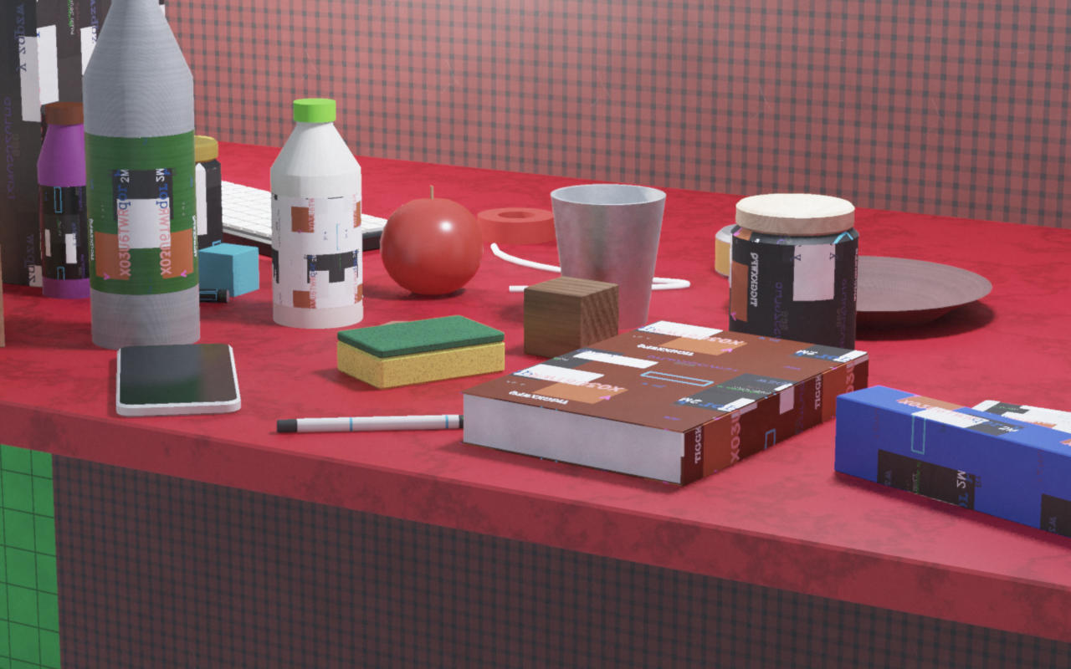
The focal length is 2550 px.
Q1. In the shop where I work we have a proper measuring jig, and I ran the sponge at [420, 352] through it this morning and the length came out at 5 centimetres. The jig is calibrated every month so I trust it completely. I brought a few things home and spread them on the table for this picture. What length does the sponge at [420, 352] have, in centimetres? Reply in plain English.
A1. Along its longest axis, the sponge at [420, 352] measures 5 centimetres.

